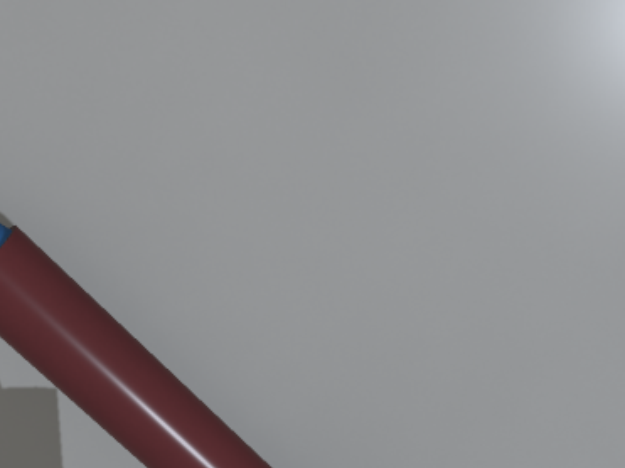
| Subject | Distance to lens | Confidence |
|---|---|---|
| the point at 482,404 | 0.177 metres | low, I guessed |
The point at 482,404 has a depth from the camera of 0.173 metres.
